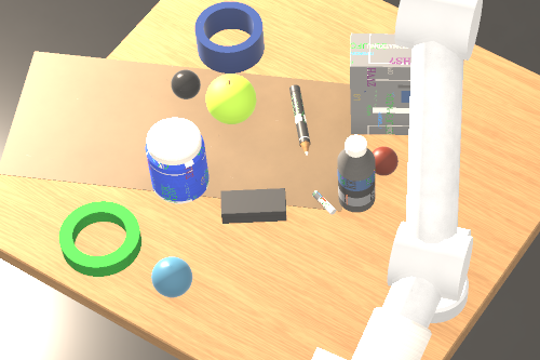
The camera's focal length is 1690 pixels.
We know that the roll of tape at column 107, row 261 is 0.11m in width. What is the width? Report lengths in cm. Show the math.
Actual size = 11.0 cm, as given
Answer: 11.0 cm
